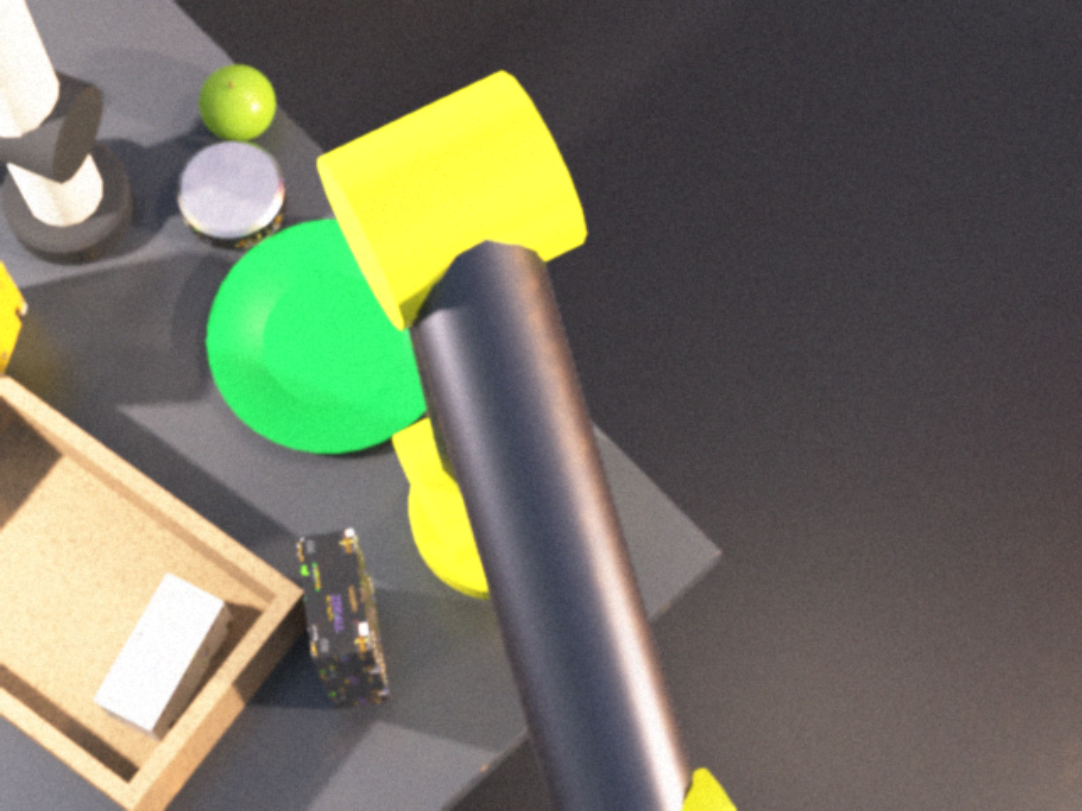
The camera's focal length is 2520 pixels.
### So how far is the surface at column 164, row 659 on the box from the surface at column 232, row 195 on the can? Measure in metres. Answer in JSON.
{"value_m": 0.38}

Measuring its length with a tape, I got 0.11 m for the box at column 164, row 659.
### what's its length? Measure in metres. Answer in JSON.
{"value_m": 0.11}

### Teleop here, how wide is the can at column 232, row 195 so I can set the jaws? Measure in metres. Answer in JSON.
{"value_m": 0.08}

